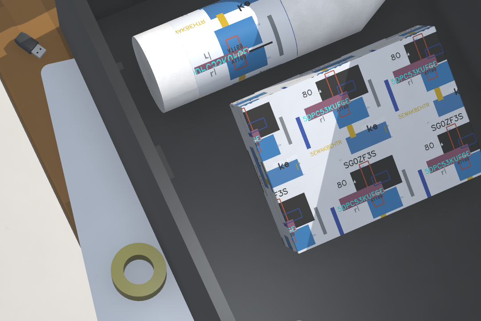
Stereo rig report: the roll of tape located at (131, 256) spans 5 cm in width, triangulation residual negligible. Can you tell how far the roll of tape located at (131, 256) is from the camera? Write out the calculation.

True span = 5.0 cm (as stated)
Opposite edges: (111, 271), (166, 271)
Span in pixels = 166 - 111 = 55 px
Focal length: about 1710 px
Distance from the camera = focal length * true span / span in pixels = 1710 * 5.0 / 55 = 155.5 cm
